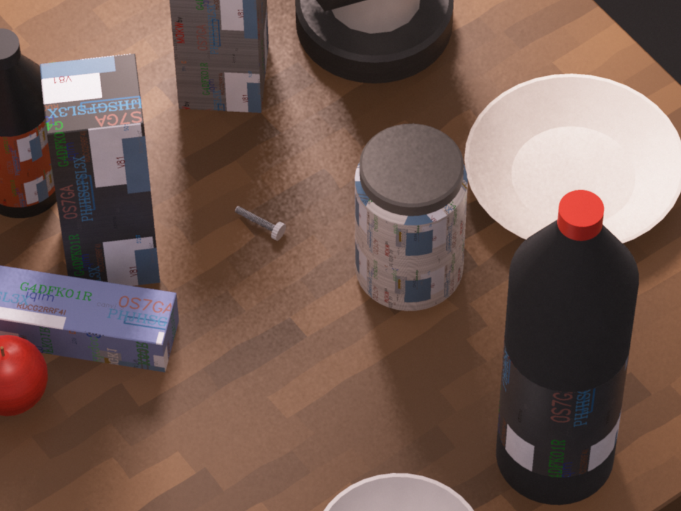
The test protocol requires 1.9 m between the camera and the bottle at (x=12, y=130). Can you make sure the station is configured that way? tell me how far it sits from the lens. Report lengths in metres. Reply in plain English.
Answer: 2.15 m or so.
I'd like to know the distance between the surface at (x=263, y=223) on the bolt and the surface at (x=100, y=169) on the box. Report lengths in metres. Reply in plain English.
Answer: About 0.19 m apart.
